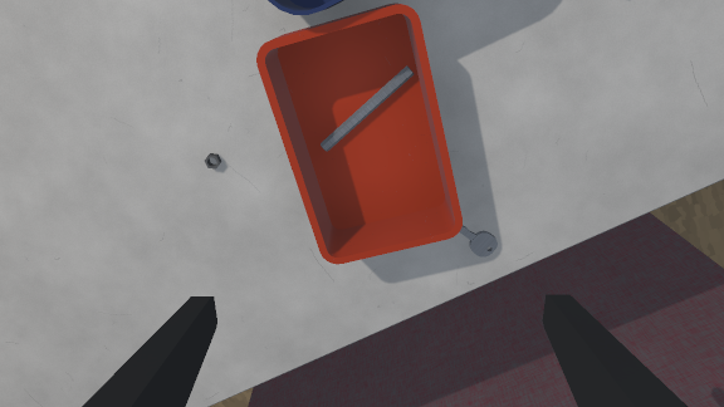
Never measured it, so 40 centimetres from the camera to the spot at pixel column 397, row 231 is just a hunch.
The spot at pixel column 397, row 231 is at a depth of 34.2 centimetres.
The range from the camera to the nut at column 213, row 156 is 34.6 centimetres.
